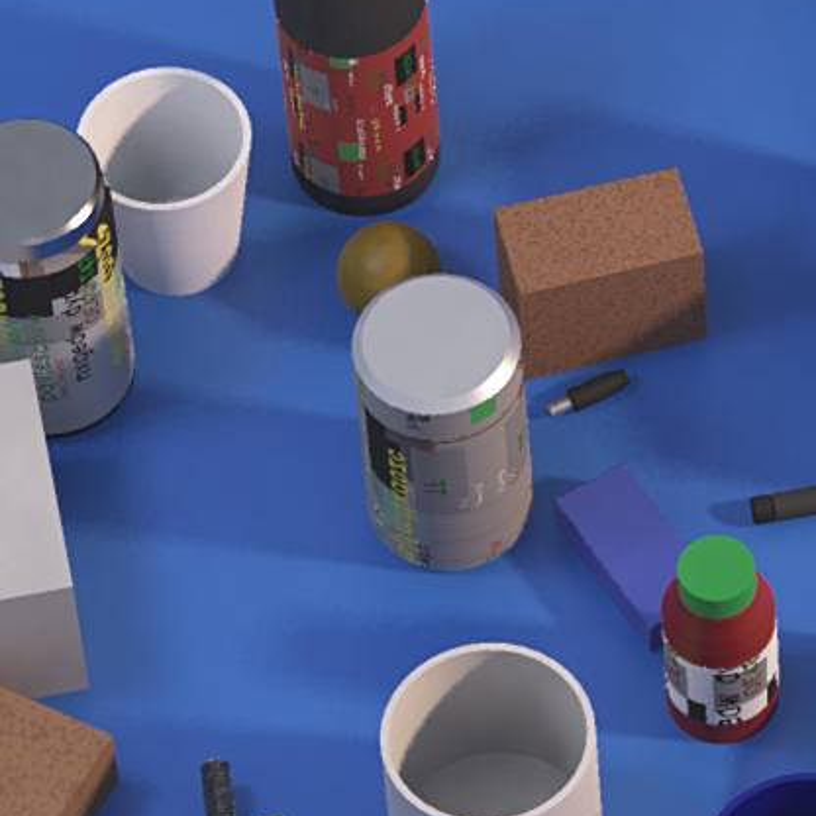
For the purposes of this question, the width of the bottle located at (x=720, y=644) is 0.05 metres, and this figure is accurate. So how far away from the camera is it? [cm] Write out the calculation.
True size = 5.0 cm (your figure)
Edge pixels: (664, 641), (776, 637)
Size in pixels = sqrt((776 - 664)^2 + (641 - 637)^2) = 112 px
Focal length: about 8860 px
Depth = focal length * true size / size in pixels = 8860 * 5.0 / 112 = 395.5 cm
